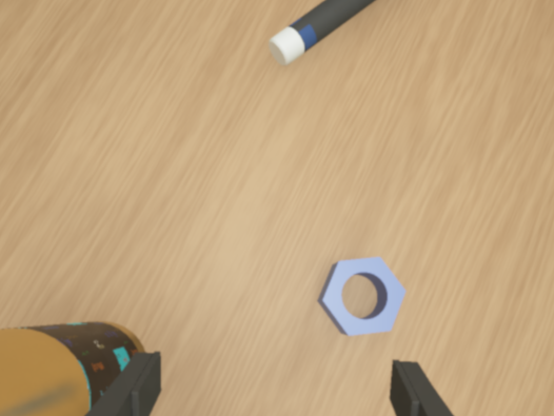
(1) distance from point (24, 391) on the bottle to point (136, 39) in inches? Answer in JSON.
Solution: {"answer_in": 8.7}
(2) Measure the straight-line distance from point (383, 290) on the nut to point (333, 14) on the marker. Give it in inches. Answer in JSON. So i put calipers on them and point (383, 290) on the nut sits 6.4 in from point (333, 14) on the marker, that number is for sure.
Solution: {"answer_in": 6.4}
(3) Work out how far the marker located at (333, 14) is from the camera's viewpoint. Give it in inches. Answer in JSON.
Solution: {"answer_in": 11.2}
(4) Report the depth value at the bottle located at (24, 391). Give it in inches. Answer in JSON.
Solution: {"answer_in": 5.1}
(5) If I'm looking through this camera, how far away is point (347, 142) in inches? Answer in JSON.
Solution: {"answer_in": 11.3}
